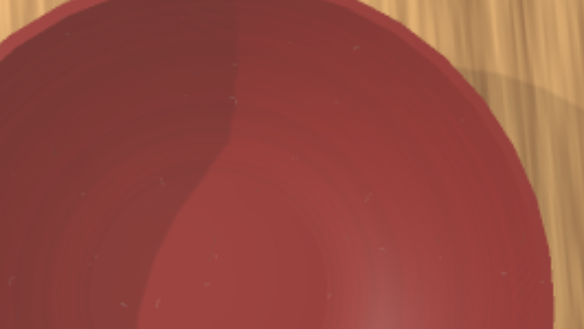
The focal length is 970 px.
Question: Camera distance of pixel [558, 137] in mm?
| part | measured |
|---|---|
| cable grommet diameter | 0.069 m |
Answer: 291

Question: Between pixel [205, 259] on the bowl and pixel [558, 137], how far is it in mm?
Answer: 112

